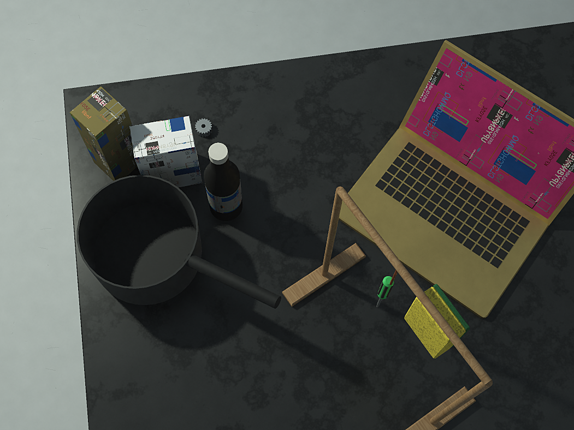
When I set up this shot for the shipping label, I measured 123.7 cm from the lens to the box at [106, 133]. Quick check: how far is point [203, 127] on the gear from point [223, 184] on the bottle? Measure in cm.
20.6 cm

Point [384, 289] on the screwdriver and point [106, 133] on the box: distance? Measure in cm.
48.5 cm

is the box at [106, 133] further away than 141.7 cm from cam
no

